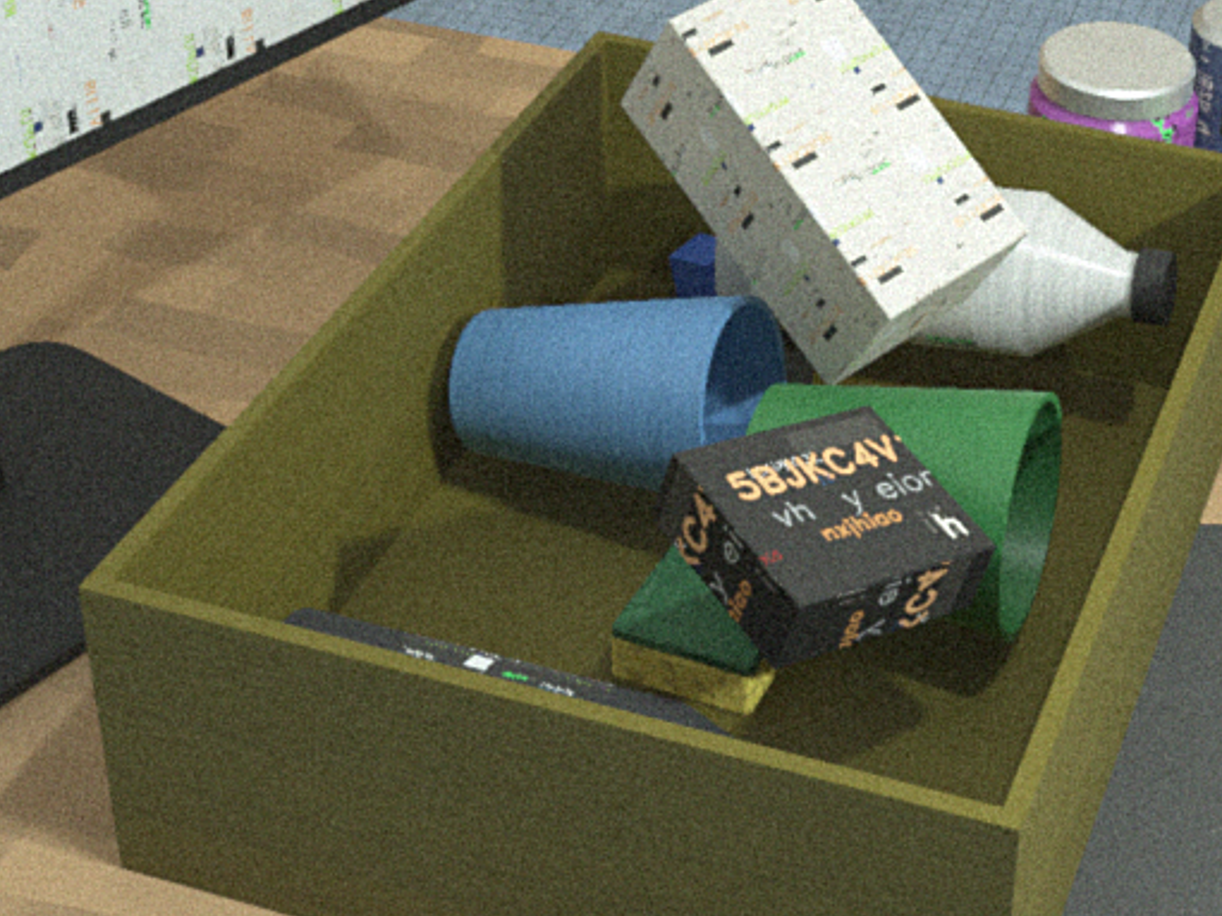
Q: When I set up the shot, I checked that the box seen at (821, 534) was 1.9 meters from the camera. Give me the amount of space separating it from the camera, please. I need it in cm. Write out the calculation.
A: Distance ≈ 190.0 cm (from the question)
So the depth is 190.0 cm.
